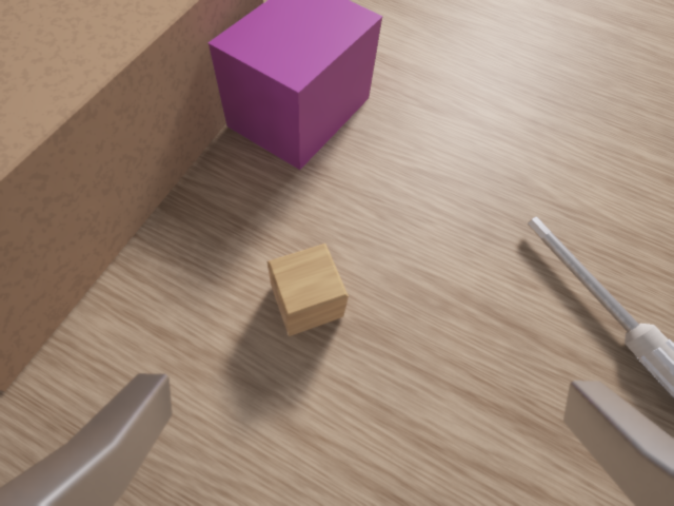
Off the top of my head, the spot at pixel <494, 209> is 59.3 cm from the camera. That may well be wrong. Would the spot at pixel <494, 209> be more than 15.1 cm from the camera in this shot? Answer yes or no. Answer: yes
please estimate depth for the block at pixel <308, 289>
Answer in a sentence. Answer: The depth is 15.9 cm.
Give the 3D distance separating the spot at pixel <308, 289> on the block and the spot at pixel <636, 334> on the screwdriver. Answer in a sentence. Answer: It's about 13.9 cm.
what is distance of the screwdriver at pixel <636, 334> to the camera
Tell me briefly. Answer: 17.4 cm or so.
